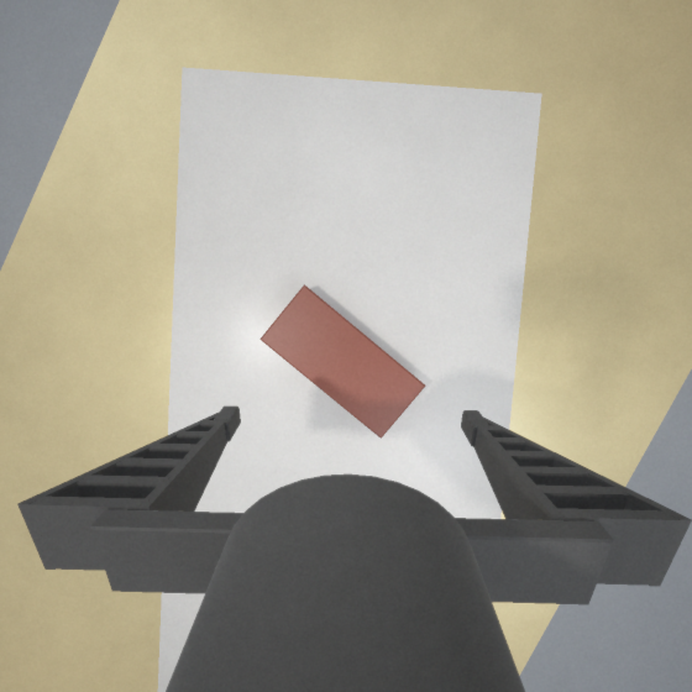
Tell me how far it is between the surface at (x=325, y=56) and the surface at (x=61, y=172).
9in
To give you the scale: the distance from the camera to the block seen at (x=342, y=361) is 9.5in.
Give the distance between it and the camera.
9.5in
